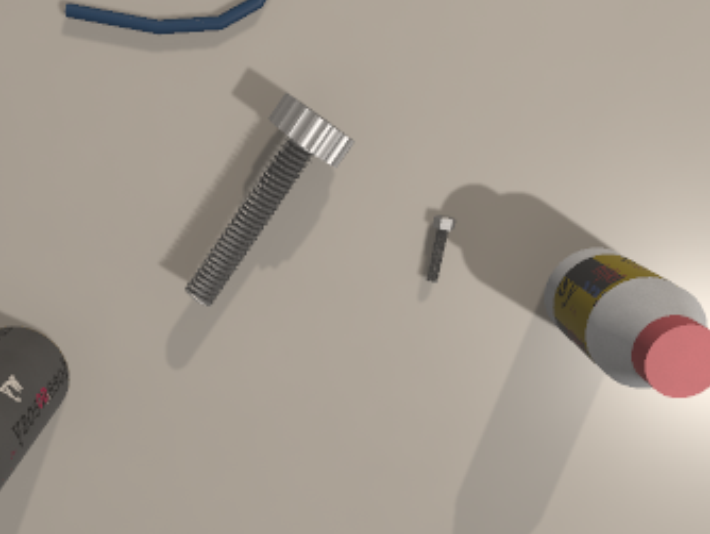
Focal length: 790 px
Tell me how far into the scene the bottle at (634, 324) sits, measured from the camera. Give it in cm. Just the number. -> 33.2
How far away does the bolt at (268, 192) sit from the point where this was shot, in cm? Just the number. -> 36.7
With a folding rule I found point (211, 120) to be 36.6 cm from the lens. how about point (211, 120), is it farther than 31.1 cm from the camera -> Yep.
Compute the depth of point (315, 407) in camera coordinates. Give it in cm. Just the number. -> 40.2
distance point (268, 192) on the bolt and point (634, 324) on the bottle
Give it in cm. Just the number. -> 15.9
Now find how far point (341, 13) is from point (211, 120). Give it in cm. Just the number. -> 7.4
